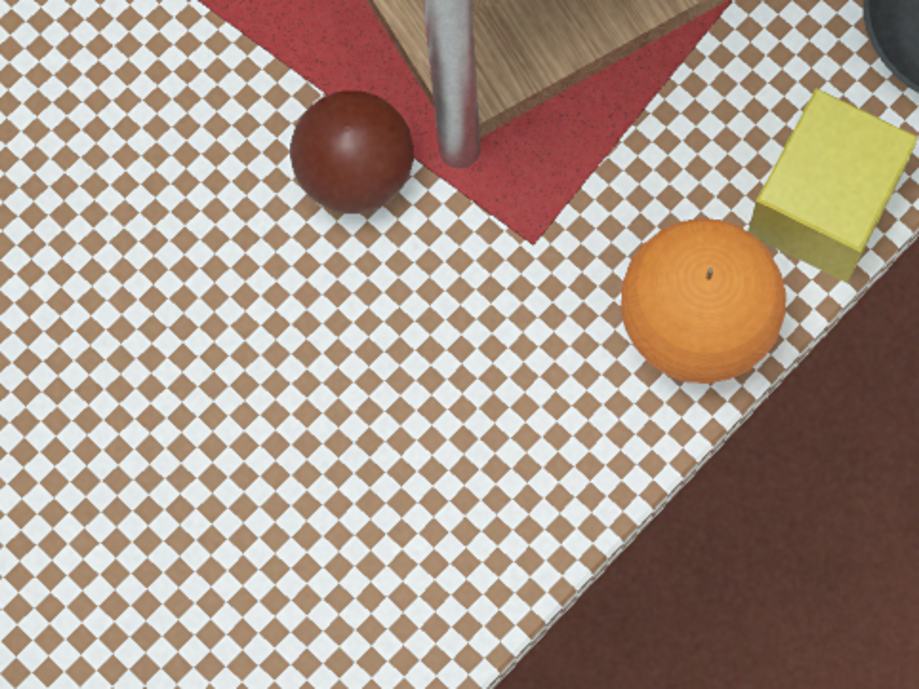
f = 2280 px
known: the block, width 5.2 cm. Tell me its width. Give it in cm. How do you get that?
Real size ≈ 5.2 cm (given)
Answer: 5.2 cm
